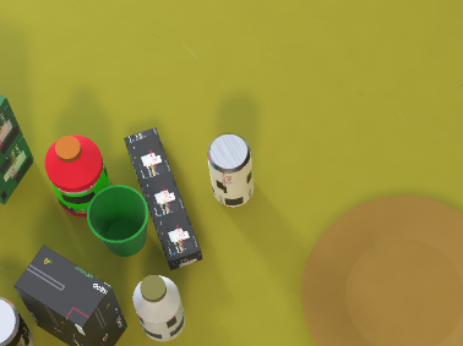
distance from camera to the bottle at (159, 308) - 1.9 metres
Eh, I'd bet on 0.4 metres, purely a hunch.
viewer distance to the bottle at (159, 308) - 1.9 metres
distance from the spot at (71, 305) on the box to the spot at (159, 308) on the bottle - 0.1 metres
